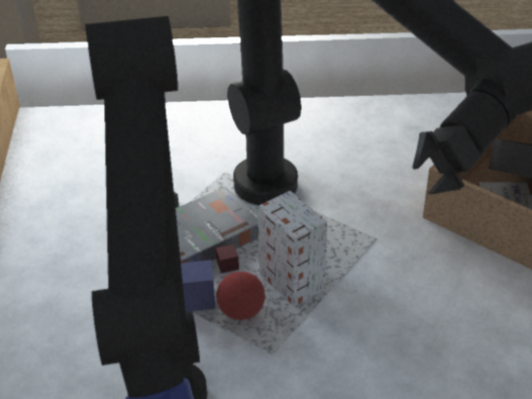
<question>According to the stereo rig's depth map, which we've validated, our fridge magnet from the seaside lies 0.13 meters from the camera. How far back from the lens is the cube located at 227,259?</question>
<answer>1.62 meters</answer>
